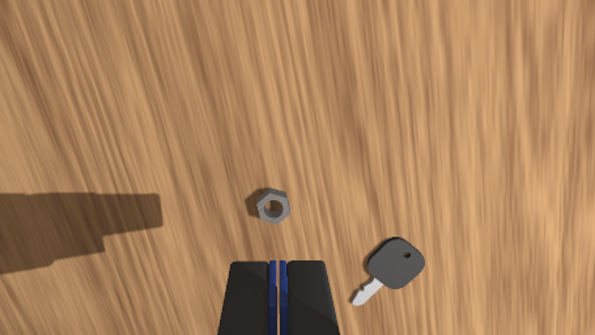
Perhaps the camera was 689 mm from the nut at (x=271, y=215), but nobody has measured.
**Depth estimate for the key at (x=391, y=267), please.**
approximately 239 mm

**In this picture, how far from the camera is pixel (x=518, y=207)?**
approximately 234 mm

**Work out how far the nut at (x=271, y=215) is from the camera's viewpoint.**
approximately 224 mm

